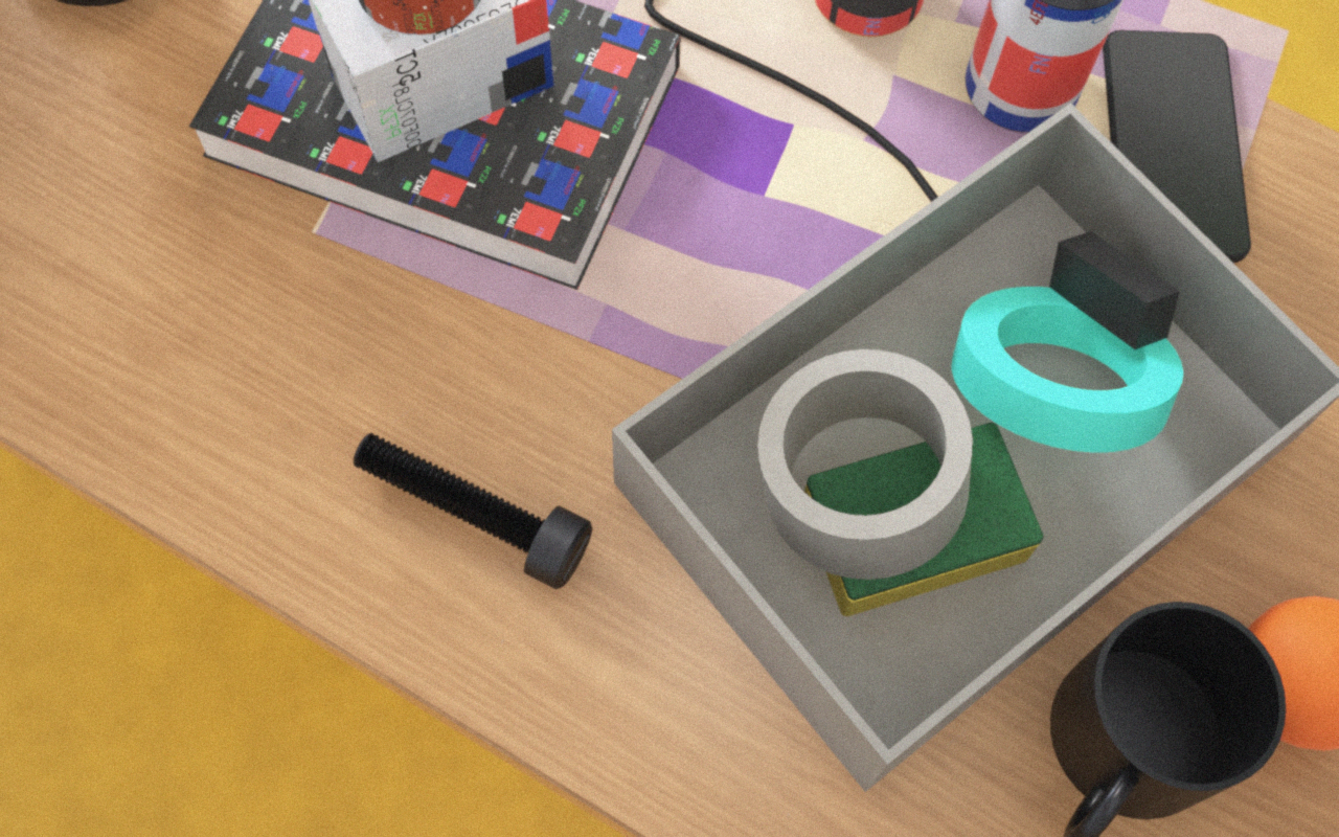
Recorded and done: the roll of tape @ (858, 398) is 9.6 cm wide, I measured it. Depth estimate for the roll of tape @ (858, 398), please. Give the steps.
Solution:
Physical span ≈ 9.6 cm (your figure)
Edge pixels: (761, 464), (970, 464)
Apparent span = 970 − 761 = 209 px
Focal length ≈ 1610 px
Distance = focal length × physical span ÷ apparent span = 1610 × 9.6 ÷ 209 = 74.0 cm
